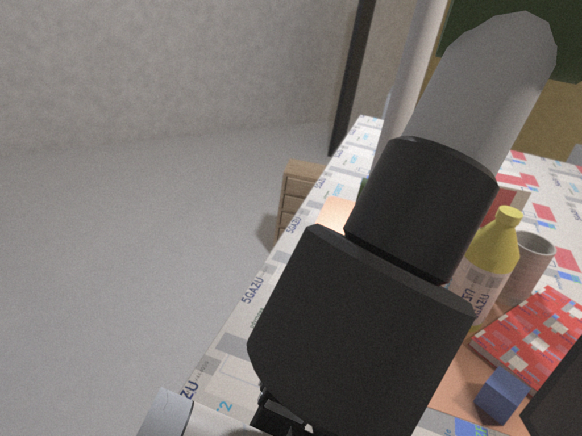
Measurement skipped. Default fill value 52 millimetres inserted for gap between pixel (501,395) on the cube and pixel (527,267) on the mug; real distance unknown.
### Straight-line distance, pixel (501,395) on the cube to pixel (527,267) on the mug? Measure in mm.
234 millimetres

